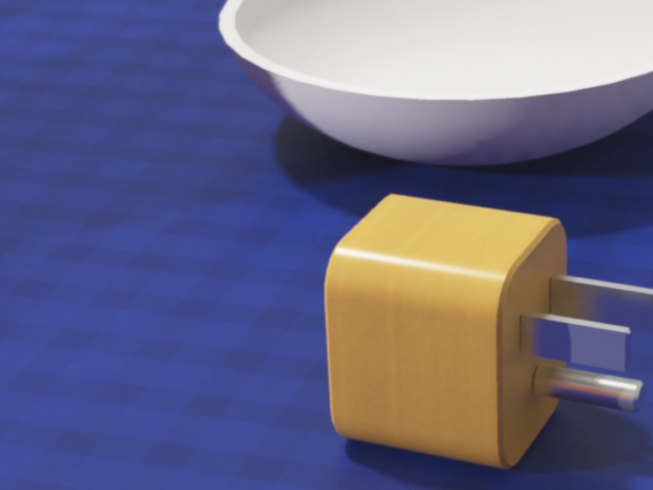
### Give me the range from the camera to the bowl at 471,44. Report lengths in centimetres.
Around 44.9 cm.

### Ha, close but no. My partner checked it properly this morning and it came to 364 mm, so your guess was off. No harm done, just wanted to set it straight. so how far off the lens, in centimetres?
That's given as 36.4 cm.

